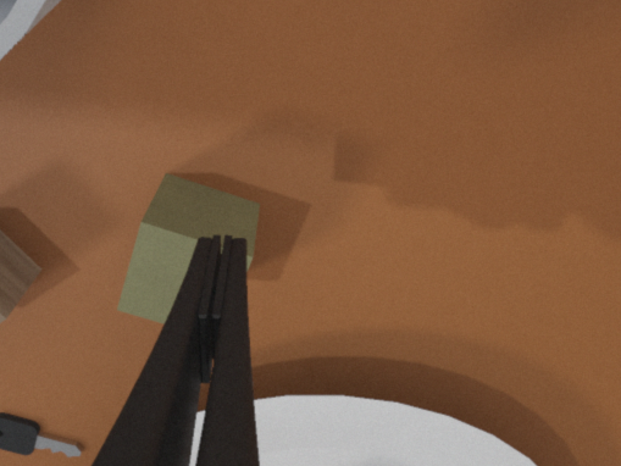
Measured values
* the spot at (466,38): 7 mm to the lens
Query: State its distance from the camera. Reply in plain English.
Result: That 7 mm doesn't fit this picture. I'd estimate 159 mm.
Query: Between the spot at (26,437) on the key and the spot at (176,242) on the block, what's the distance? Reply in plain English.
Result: I'd say 143 mm.
